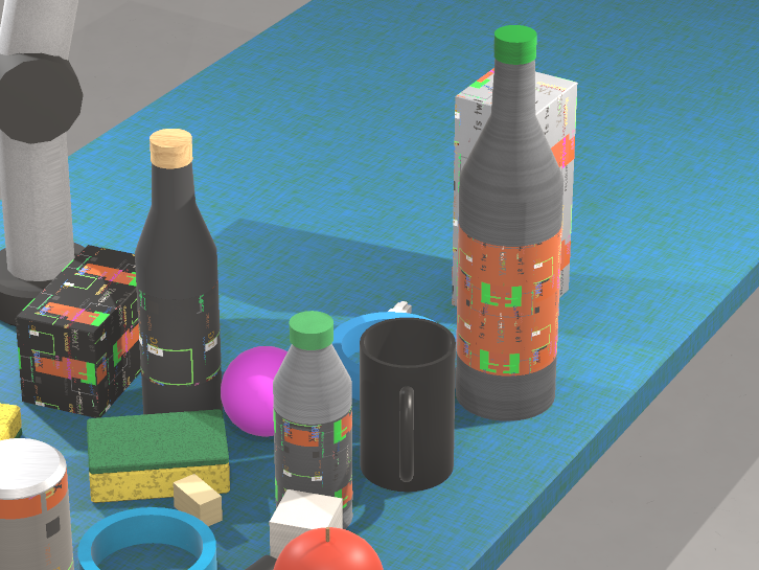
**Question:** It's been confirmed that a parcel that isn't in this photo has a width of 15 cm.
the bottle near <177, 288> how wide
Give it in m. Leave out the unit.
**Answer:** 0.06

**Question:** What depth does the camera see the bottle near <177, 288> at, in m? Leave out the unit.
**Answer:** 1.76

